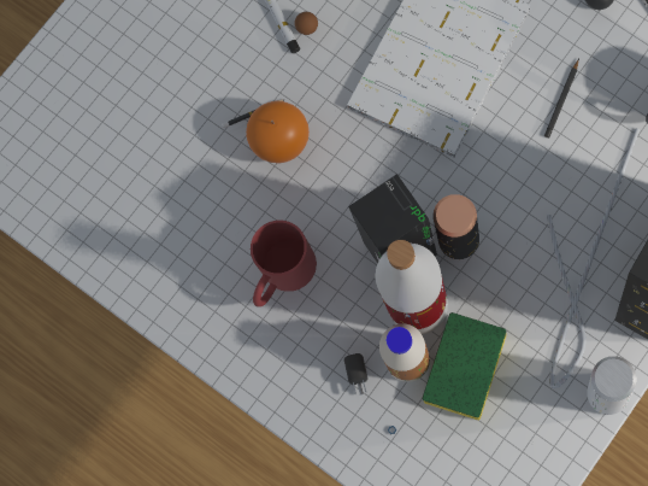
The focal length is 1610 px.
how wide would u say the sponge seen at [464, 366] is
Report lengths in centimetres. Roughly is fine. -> 7 centimetres, roughly.
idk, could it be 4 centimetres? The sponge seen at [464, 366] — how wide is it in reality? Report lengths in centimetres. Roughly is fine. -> I'd put it at 7 centimetres.
